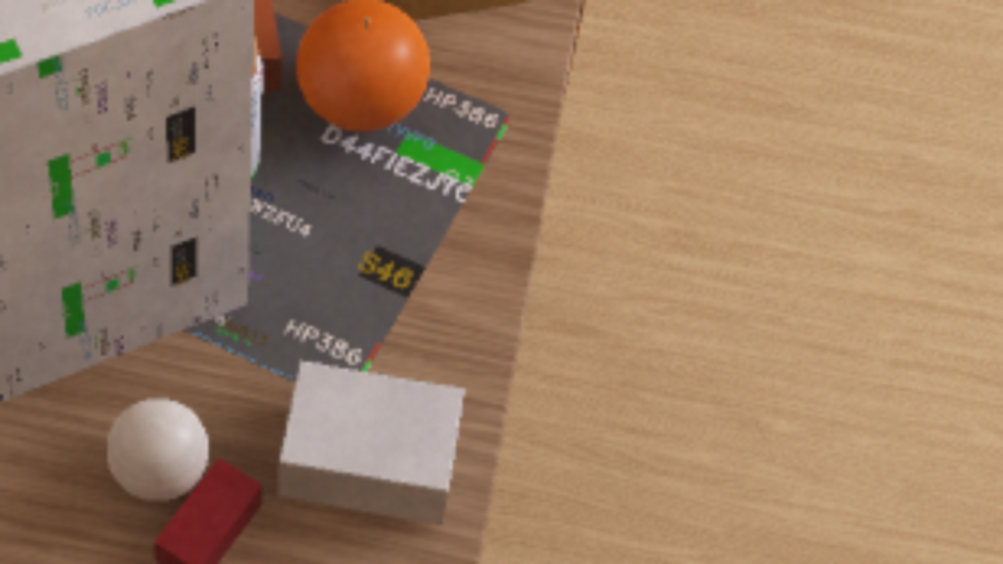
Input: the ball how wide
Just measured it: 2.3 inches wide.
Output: 2.3 inches
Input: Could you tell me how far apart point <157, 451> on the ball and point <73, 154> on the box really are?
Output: 8.1 inches
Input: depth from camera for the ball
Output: 54.7 inches
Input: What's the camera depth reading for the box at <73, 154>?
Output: 50.8 inches
